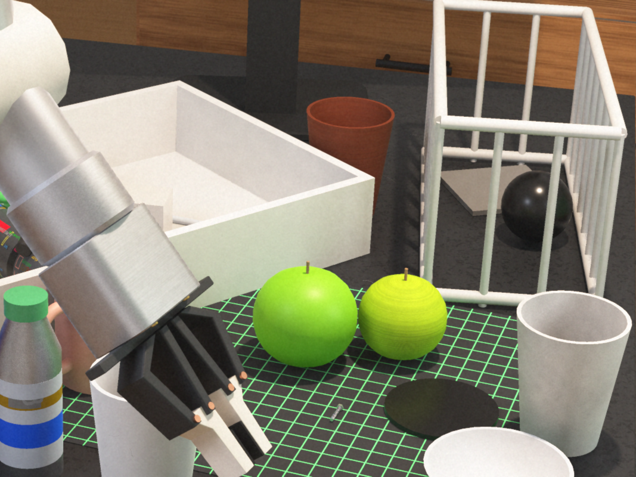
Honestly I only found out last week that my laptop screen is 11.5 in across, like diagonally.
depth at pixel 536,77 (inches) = 90.1
